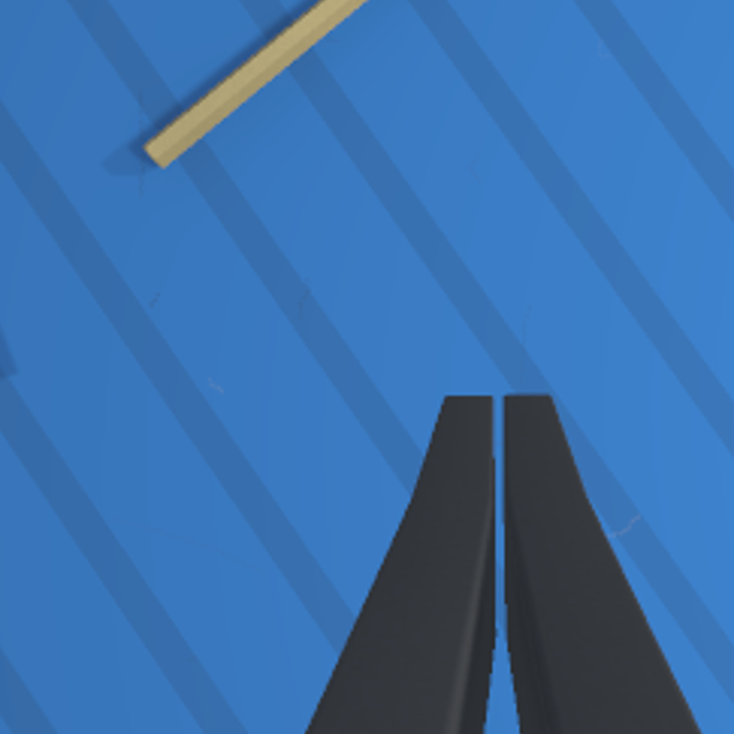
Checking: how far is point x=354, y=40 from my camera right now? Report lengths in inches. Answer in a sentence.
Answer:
I'd estimate 8.4 inches.
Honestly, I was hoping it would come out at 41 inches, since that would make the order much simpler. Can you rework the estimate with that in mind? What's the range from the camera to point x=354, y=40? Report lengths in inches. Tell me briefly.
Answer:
Roughly 8.4 inches.
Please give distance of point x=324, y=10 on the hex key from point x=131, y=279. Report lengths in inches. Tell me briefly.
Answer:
2.3 inches or so.
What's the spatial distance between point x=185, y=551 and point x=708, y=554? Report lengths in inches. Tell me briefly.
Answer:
approx 3.6 inches
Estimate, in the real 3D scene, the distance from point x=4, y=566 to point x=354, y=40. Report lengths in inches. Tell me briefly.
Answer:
Roughly 4.4 inches.
